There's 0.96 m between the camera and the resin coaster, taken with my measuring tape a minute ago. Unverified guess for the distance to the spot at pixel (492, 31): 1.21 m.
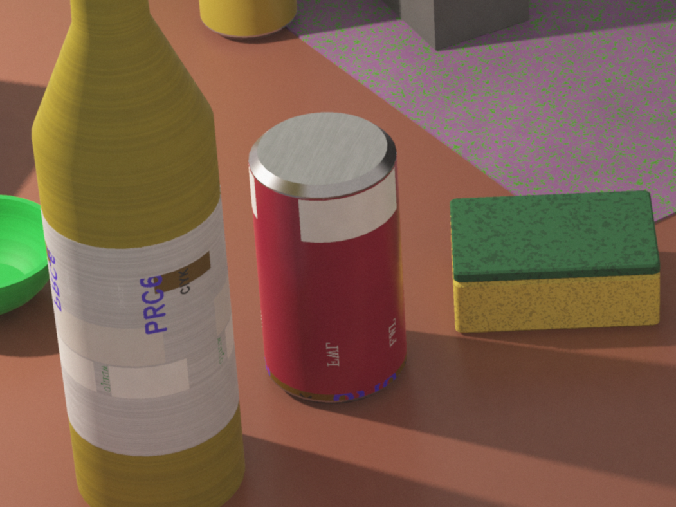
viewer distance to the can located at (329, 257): 1.39 m.
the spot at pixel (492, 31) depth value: 1.7 m.
